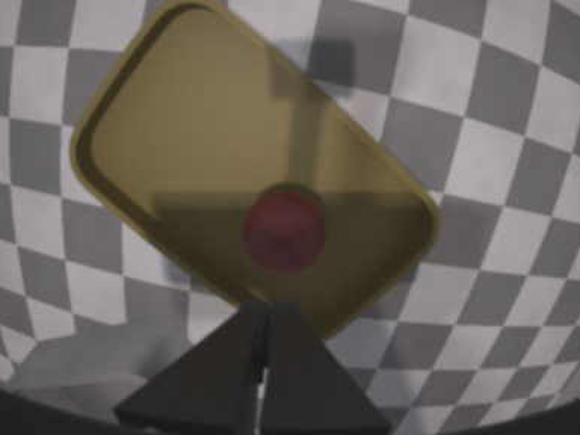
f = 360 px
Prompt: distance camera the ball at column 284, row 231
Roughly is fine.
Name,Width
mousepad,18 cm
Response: It's roughly 15 cm from the lens.

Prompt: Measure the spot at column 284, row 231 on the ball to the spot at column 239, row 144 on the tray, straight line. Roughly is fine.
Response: My estimate is 5 cm.

